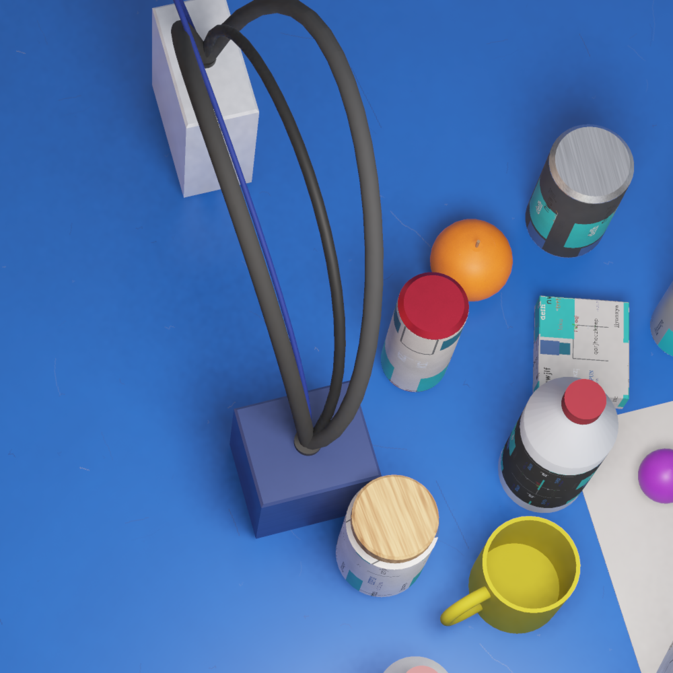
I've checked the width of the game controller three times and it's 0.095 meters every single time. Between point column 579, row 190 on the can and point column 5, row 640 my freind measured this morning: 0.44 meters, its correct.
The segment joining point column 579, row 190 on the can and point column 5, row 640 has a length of 0.44 meters.
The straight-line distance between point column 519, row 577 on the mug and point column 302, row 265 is 0.24 meters.
